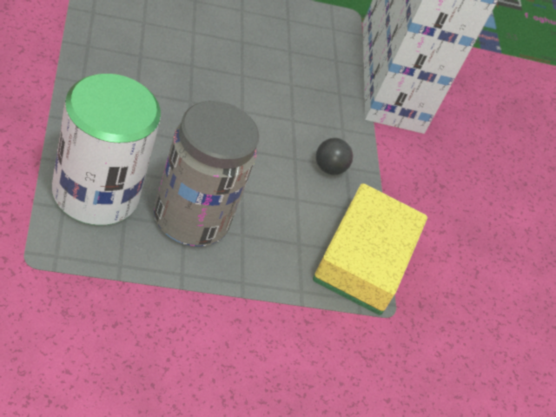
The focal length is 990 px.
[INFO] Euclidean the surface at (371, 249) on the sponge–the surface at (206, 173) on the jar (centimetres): 16.8
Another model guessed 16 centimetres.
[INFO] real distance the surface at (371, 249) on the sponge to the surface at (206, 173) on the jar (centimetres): 16.8
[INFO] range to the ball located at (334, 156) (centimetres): 91.5
